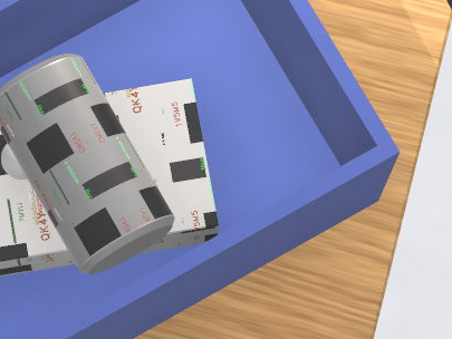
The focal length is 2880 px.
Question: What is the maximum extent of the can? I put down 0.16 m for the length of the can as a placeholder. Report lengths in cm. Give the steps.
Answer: Depth ≈ 173.4 cm
Edge pixels: (27, 69), (133, 255)
Apparent size = √((133 − 27)² + (255 − 69)²) = 214 px
Real size = depth × apparent size / focal length = 173.4 × 214 / 2880 = 12.9 cm
